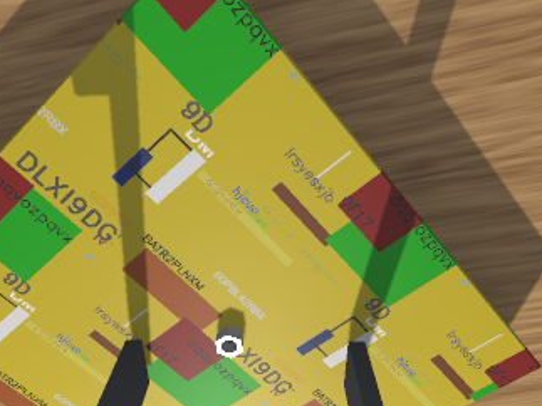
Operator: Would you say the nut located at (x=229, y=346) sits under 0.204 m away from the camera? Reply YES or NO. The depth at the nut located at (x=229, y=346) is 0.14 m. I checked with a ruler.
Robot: YES
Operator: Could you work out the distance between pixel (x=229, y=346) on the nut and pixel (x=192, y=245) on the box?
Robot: I get 0.041 m.
